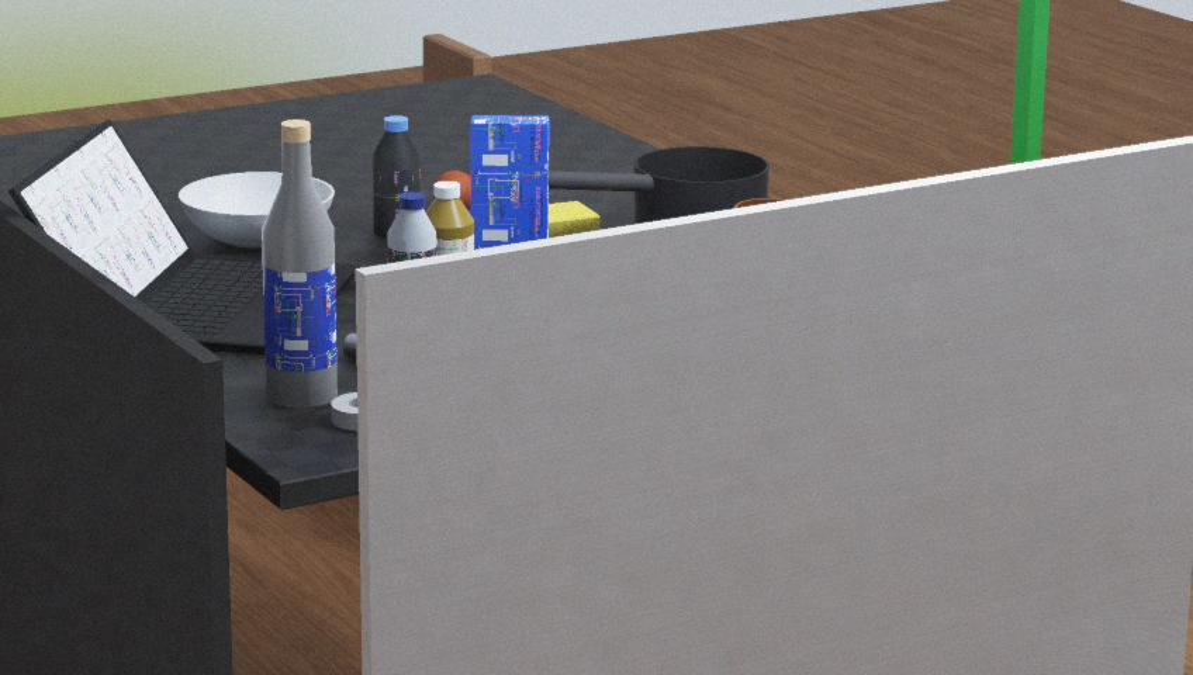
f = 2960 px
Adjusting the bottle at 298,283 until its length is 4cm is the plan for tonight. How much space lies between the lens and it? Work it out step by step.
Physical size ≈ 30.7 cm
Edge pixels: (295, 120), (301, 406)
Apparent size = √((301 − 295)² + (406 − 120)²) = 286 px
Distance from the camera = focal length × physical size ÷ apparent size = 2960 × 30.7 ÷ 286 = 317.7 cm
